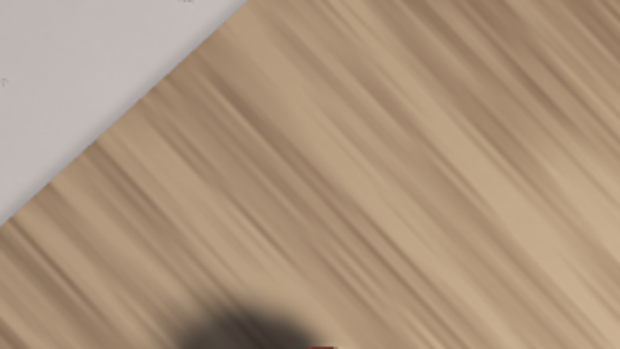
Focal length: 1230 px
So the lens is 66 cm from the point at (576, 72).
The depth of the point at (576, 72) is 66 cm.
